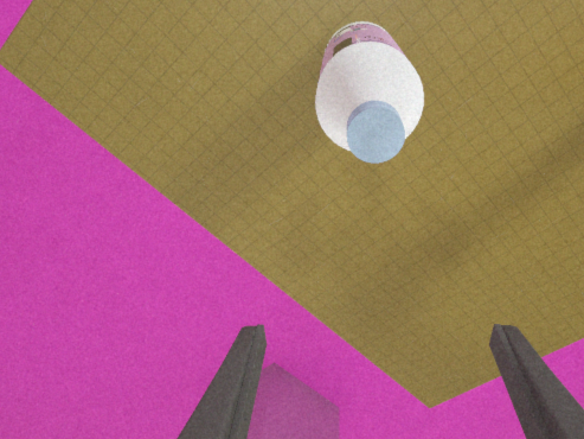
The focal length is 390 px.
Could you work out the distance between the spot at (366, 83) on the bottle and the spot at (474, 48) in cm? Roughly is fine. 19 centimeters
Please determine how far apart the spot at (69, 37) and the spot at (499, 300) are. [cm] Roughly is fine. 55 centimeters
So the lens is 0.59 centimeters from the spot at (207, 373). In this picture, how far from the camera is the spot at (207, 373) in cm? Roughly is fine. That 0.59 centimeters doesn't fit this picture. I'd estimate 176 centimeters.
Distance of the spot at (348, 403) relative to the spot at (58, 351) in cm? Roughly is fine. 124 centimeters
